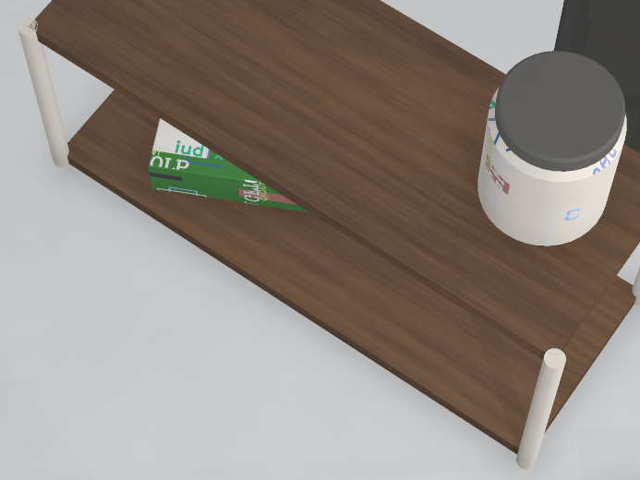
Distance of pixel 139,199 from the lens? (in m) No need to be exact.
1.44 m.
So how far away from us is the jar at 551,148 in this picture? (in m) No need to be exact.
Somewhere near 1.13 m.
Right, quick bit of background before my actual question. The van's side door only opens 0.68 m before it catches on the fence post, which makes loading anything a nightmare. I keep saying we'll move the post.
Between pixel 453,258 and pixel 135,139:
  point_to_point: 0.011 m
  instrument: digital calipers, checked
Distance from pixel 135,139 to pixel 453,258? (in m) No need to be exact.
0.011 m can't be right. It looks like about 0.34 m.
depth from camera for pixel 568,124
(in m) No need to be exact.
1.13 m or so.
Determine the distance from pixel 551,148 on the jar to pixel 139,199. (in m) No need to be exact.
About 0.42 m, straight-line.
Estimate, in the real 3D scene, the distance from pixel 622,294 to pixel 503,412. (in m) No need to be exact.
Approximately 0.13 m.
